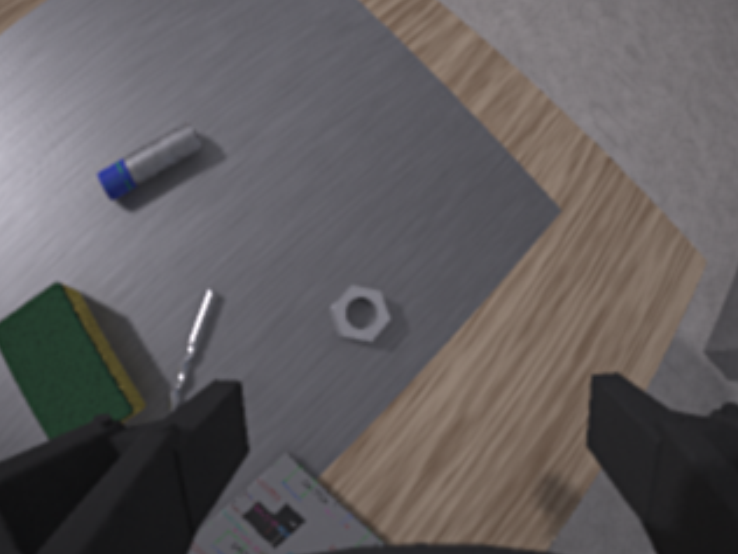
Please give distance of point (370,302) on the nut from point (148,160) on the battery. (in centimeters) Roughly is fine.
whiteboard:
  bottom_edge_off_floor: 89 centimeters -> 17 centimeters
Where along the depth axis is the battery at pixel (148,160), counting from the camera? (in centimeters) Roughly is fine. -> 31 centimeters
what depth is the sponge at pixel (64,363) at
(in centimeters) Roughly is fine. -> 26 centimeters
